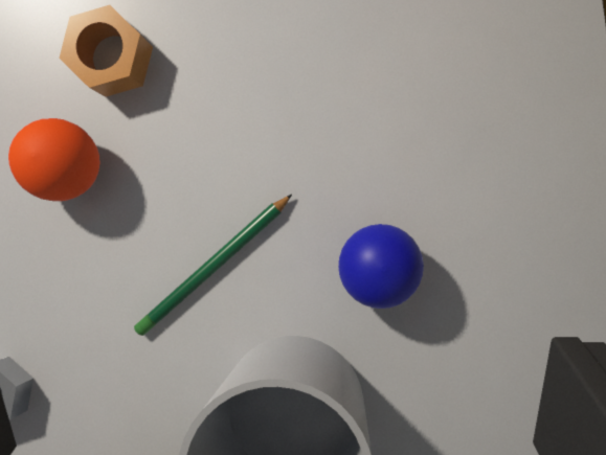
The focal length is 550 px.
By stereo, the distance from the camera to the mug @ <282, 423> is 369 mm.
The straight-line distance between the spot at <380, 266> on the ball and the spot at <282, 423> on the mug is 134 mm.
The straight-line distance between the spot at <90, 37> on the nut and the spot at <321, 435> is 306 mm.
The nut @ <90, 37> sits 371 mm from the camera.
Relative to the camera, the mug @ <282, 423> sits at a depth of 369 mm.
